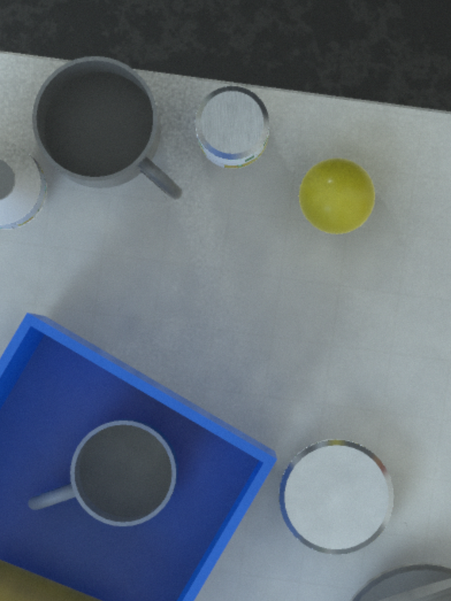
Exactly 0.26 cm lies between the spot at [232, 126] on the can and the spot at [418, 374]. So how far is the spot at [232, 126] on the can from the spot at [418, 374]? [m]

About 0.26 metres, going by the photo. Is 0.26 cm a typo?

